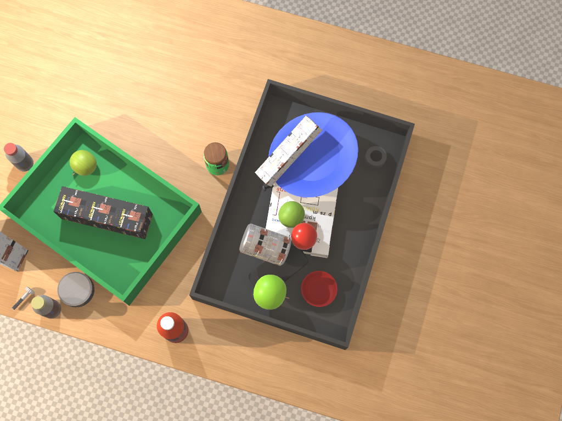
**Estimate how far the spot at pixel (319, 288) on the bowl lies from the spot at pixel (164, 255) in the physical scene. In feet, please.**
1.3 ft.

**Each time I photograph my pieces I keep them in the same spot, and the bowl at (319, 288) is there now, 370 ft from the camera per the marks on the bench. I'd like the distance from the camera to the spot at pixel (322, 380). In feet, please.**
5.8 ft.

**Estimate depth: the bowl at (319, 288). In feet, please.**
370 ft can't be right. It looks like about 6 ft.

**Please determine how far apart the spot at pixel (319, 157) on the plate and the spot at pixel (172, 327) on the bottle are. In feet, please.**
1.9 ft.

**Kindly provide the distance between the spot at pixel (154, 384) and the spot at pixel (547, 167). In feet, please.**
5.1 ft.

